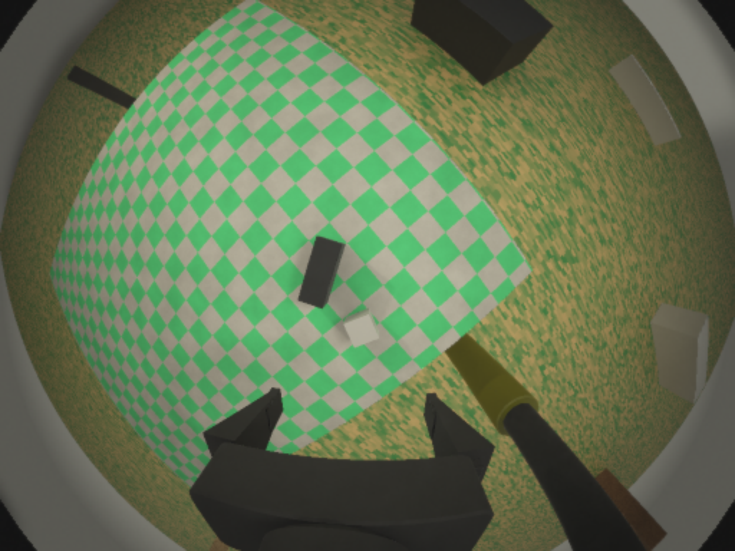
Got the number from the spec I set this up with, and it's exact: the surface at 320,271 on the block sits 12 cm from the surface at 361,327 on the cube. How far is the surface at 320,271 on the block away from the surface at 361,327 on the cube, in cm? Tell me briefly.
12 cm
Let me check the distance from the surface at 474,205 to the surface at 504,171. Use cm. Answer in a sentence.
It comes to 135.1 cm.
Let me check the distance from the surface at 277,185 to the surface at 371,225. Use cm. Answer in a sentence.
It comes to 20.1 cm.
